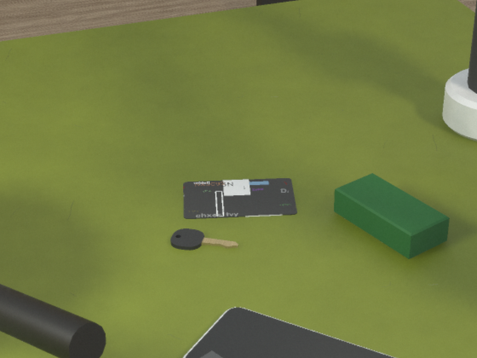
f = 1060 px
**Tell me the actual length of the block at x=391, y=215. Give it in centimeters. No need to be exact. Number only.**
9

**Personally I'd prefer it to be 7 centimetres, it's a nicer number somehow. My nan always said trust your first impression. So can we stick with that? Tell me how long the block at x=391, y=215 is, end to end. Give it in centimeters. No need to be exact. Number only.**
9

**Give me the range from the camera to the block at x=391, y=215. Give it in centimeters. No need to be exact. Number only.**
76

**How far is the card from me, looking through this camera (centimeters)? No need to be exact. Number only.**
82

